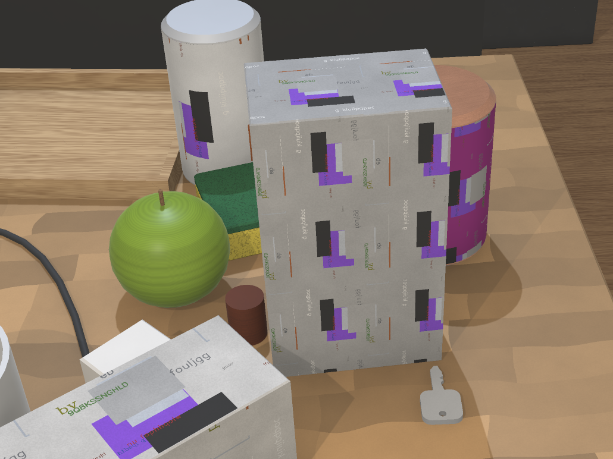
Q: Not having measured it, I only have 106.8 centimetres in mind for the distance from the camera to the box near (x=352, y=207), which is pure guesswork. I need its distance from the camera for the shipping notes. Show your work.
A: True span ≈ 9.5 cm
Endpoints: (259, 220), (448, 202)
Span in pixels = √((448 - 259)² + (220 - 202)²) = 190 px
Focal length ≈ 1000 px
Depth = focal length × true span / span in pixels = 1000 × 9.5 / 190 = 50.0 cm
